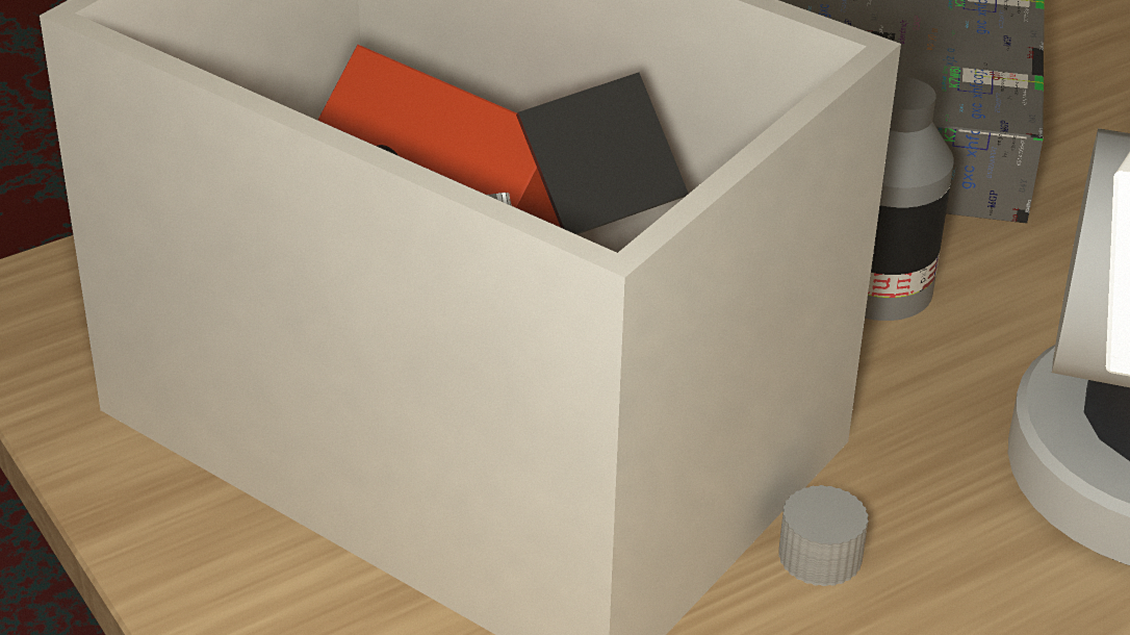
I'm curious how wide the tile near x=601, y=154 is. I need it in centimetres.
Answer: Close to 5.7 cm.
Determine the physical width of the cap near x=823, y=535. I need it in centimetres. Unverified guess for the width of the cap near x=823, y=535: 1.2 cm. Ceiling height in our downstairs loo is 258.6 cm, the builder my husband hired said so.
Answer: Probably around 3.6 cm.
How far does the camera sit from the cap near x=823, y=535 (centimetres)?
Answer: It's roughly 91.3 cm from the lens.
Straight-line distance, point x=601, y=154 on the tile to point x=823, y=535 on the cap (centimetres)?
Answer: About 19.4 cm apart.
